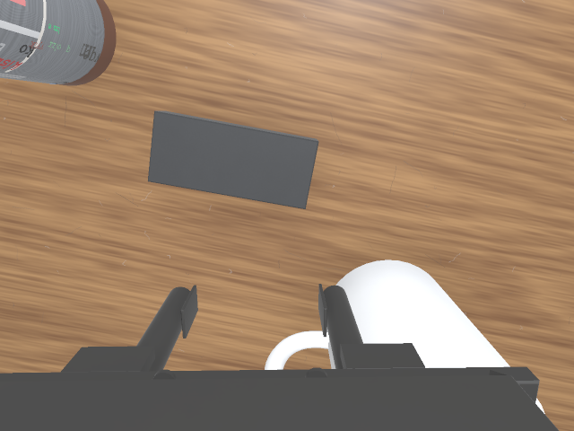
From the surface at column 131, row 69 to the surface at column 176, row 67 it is 2.6 cm.
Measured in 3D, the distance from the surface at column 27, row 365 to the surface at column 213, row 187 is 19.1 cm.
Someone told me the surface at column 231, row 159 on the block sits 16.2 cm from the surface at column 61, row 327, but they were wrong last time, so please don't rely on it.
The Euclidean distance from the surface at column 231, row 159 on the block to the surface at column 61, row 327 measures 16.8 cm.
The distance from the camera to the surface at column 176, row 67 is 22.6 cm.
